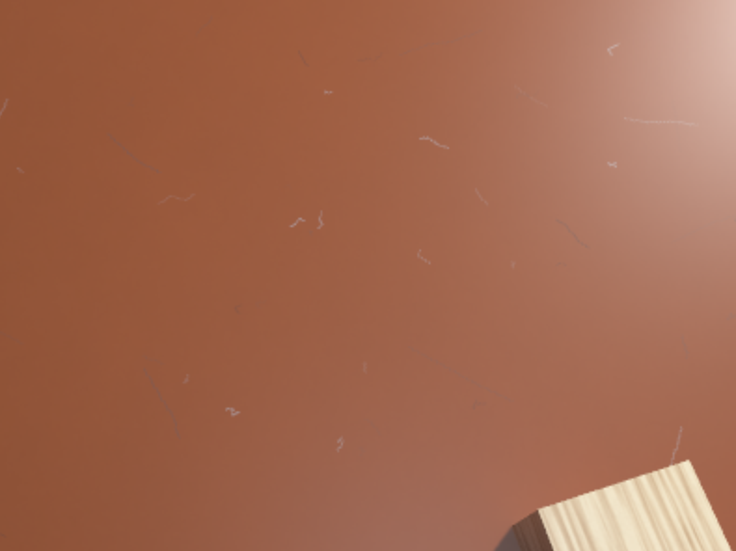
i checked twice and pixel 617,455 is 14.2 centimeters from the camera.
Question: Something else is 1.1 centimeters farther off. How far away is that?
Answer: 15.3 centimeters

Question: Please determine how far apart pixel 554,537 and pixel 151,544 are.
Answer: 7.2 centimeters

